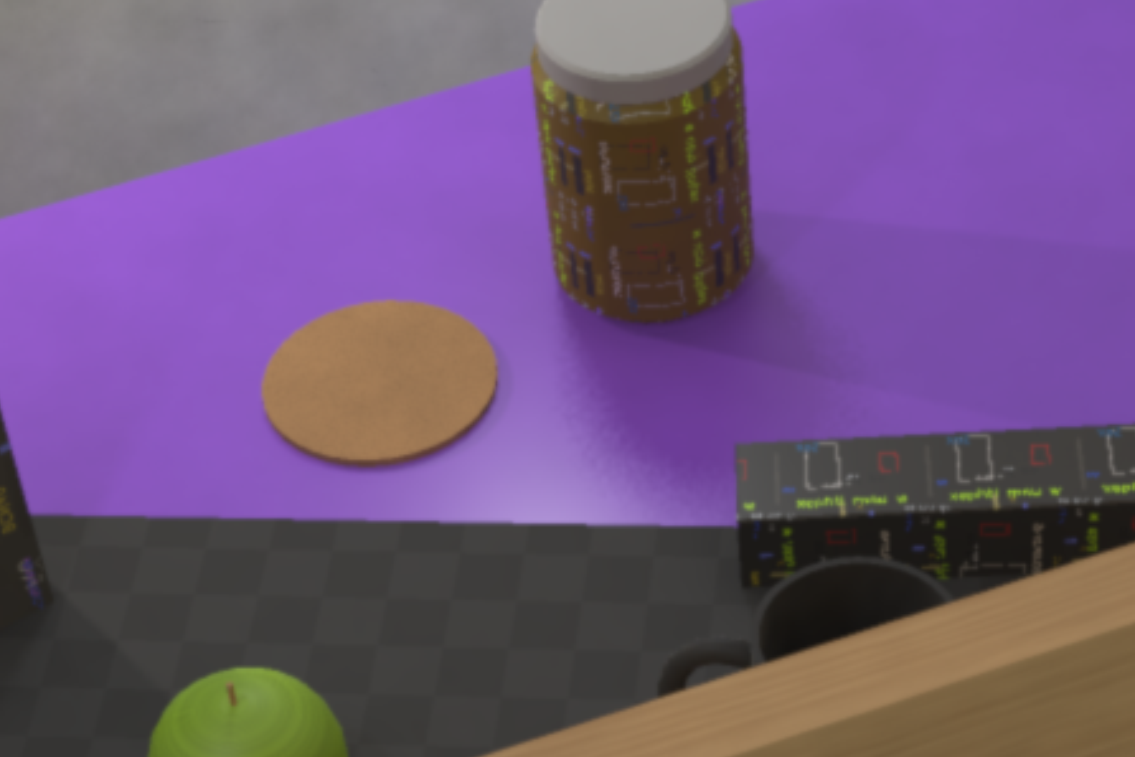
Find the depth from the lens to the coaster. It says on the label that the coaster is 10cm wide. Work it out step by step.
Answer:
Physical size = 10.0 cm (your figure)
Opposite edges: (262, 383), (496, 383)
Size in the image = 496 - 262 = 234 px
Focal length ≈ 3520 px
Distance = focal length * physical size / size in the image = 3520 * 10.0 / 234 = 150.4 cm
